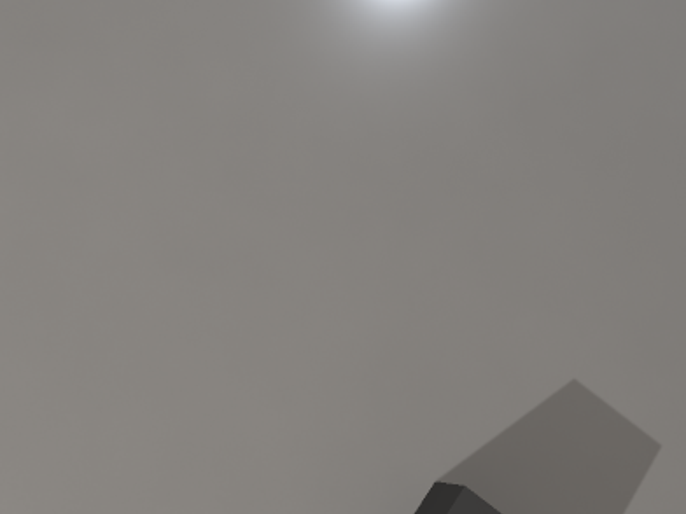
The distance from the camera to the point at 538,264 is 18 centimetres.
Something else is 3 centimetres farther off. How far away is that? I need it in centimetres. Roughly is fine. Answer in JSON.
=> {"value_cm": 21}
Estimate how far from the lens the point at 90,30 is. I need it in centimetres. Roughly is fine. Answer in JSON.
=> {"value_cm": 17}
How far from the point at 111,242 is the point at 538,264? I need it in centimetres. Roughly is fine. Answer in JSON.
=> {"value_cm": 9}
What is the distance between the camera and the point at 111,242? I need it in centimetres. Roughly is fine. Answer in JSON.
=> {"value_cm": 16}
